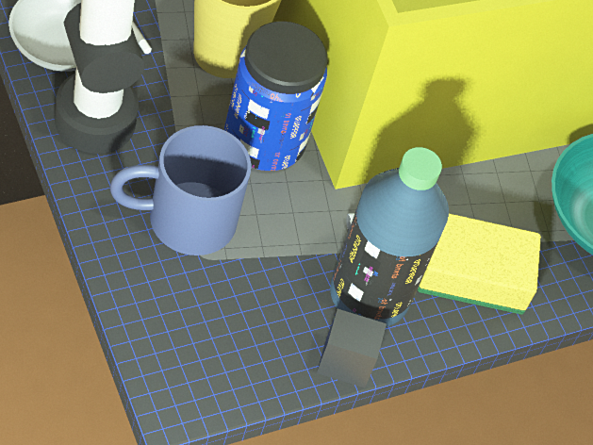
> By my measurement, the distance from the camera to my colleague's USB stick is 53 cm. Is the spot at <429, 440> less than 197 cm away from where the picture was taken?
No
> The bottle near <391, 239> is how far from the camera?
127 cm
